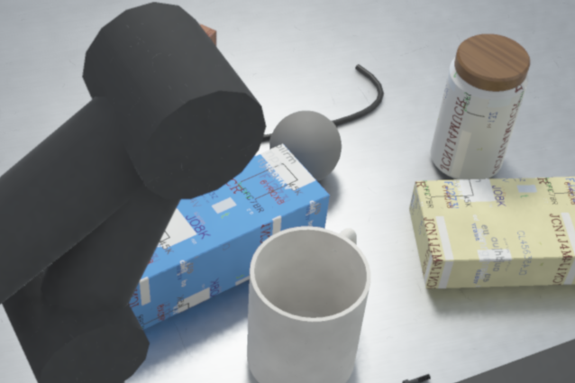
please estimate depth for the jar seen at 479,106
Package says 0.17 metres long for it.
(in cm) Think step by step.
Real size ≈ 17.0 cm (from the question)
Edge pixels: (459, 178), (500, 35)
Size in pixels = √((500 - 459)² + (178 - 35)²) = 149 px
Focal length ≈ 1010 px
Depth = focal length · real size / size in pixels = 1010 · 17.0 / 149 = 115.2 cm
